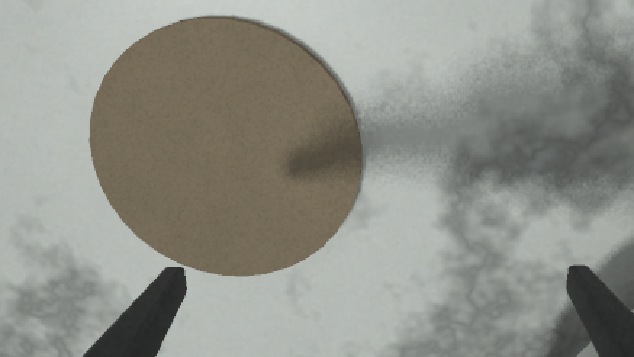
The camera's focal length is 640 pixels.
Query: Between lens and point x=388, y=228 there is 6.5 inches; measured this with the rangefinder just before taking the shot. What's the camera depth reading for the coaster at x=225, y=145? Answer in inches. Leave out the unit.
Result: 6.3
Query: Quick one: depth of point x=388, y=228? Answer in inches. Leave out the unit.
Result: 6.5
